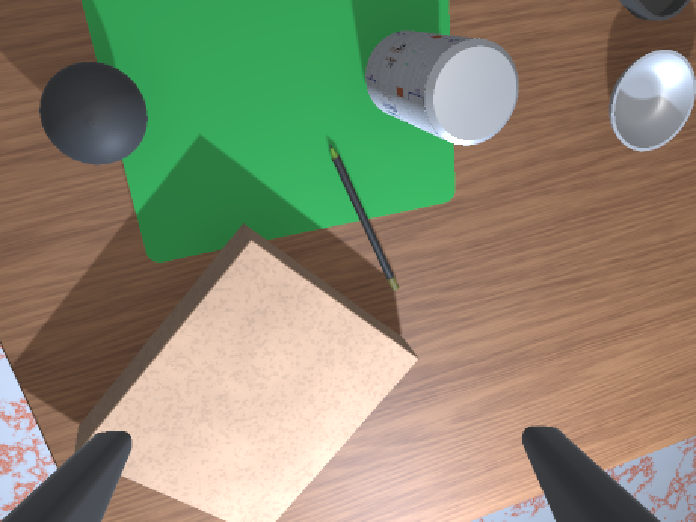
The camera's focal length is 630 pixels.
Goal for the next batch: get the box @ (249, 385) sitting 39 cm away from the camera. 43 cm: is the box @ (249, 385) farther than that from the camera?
yes
